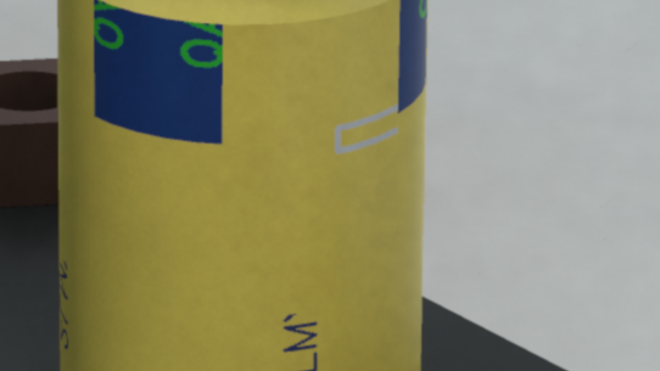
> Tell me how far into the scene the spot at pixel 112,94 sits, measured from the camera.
Looks like 90.3 centimetres.
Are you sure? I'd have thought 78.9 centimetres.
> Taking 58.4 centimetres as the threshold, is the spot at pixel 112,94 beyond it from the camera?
yes
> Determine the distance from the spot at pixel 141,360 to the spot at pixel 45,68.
15 centimetres
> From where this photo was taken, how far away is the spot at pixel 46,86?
The spot at pixel 46,86 sits about 105.7 centimetres away.
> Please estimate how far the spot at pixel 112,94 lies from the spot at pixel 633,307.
My estimate is 190.1 centimetres.
